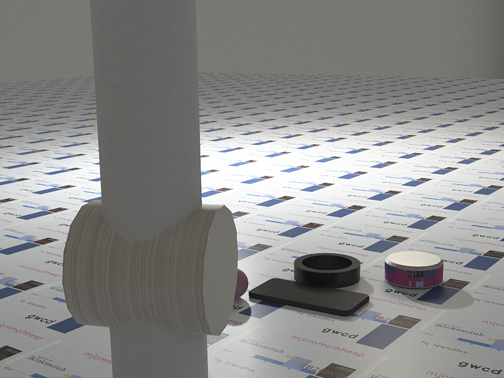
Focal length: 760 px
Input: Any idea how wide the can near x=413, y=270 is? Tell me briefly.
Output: Probably around 83 millimeters.
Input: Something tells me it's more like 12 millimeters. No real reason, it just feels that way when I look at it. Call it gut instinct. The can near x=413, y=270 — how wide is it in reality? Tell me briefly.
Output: I'd put it at 83 millimeters.
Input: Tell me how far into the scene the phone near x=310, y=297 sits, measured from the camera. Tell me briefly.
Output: 1044 millimeters, roughly.
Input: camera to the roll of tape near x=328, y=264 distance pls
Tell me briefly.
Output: About 1185 millimeters.
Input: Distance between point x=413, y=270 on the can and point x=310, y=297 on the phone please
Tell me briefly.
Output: Roughly 159 millimeters in a straight line.
